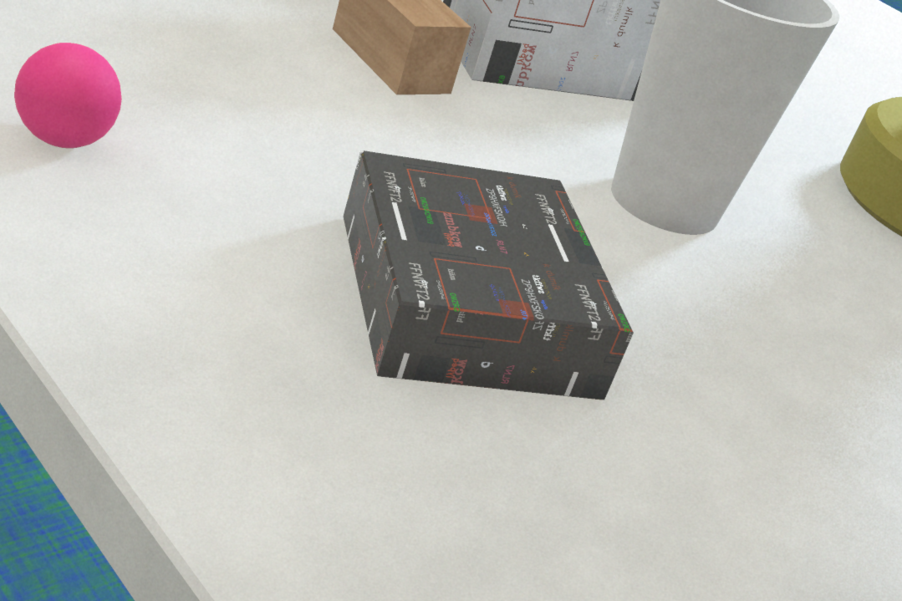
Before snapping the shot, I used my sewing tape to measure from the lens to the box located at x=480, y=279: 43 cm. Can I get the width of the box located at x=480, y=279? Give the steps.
Depth = 43.0 cm (your figure)
Opposite edges: (353, 261), (612, 288)
Size in pixels = √((612 - 353)² + (288 - 261)²) = 260 px
Focal length ≈ 1310 px
Real size = depth × size in pixels / focal length = 43.0 × 260 / 1310 = 8.5 cm
